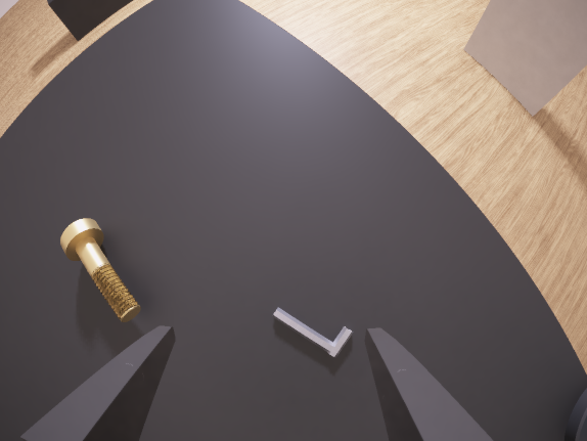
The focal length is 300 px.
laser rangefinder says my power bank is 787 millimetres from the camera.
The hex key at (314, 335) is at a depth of 194 millimetres.
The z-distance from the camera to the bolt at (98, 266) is 191 millimetres.
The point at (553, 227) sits 939 millimetres from the camera.
